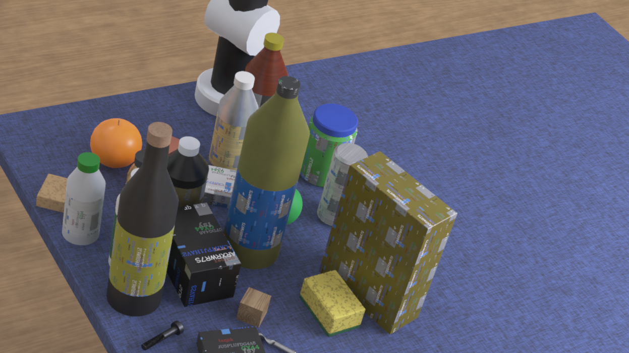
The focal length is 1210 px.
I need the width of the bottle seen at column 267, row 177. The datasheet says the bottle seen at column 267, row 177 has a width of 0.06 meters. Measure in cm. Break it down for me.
Real span ≈ 6.0 cm (given)
So the width is 6.0 cm.
